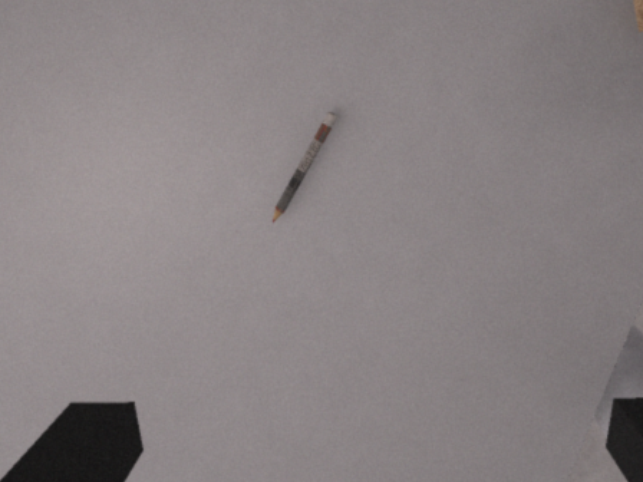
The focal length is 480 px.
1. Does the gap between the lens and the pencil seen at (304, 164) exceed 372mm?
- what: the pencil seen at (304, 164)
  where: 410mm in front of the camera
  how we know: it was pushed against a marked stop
yes
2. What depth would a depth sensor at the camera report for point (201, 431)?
526mm.
